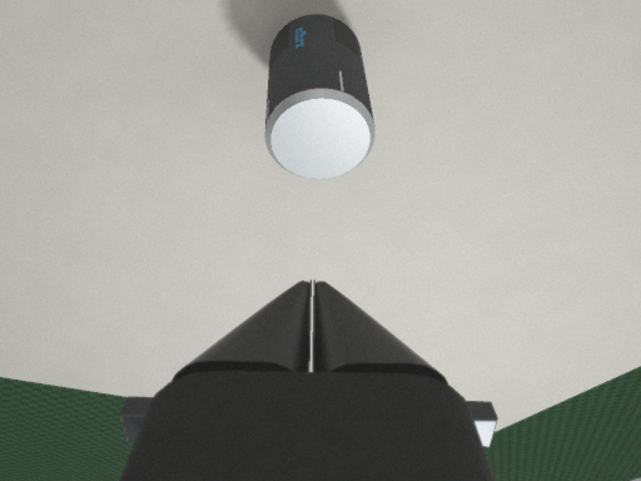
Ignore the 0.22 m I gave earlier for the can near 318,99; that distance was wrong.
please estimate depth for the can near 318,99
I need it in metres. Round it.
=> 0.3 m.
